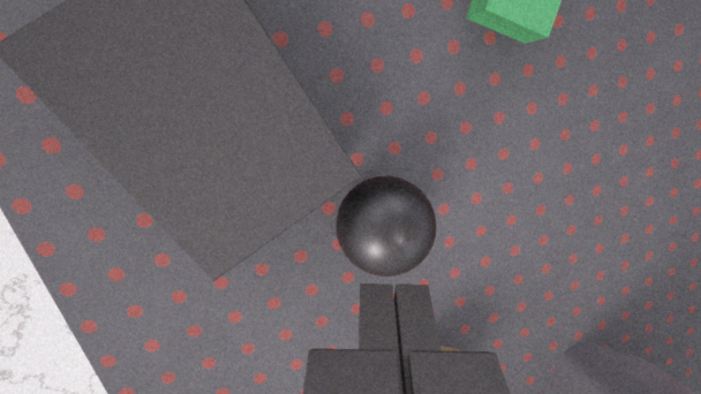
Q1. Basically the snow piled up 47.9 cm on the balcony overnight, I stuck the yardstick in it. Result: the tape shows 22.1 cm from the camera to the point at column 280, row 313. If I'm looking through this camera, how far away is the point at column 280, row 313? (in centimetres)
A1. 22.1 centimeters.

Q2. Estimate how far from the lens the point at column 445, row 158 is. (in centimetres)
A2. 22 centimeters.

